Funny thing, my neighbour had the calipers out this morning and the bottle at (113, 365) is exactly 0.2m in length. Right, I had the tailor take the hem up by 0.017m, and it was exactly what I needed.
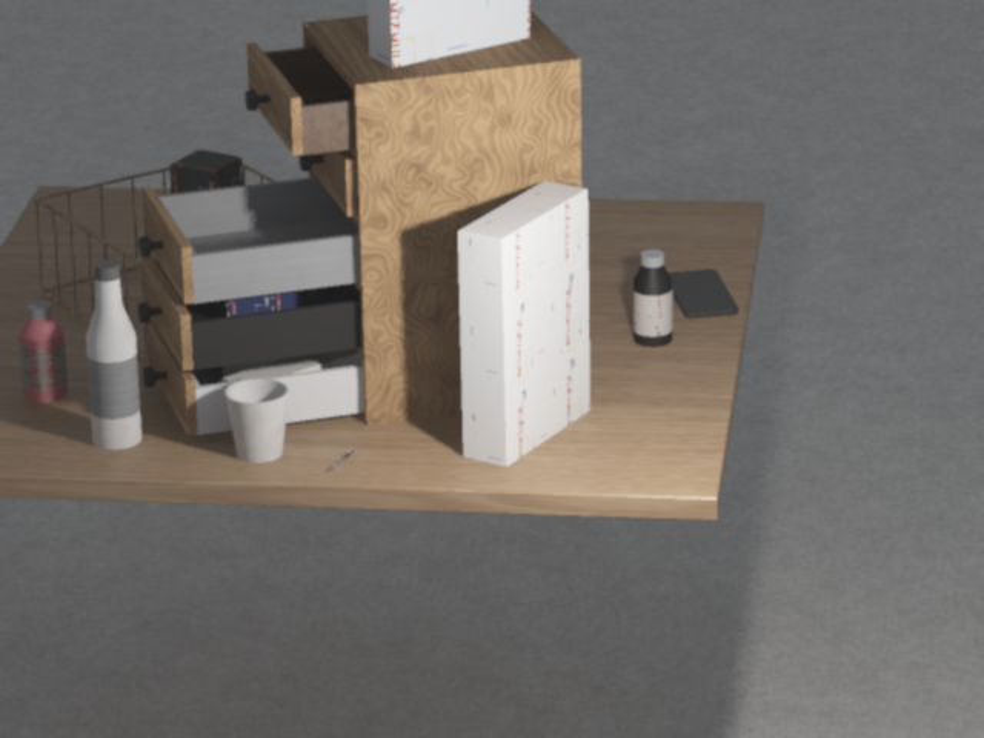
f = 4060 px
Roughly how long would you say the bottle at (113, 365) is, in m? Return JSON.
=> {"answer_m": 0.2}
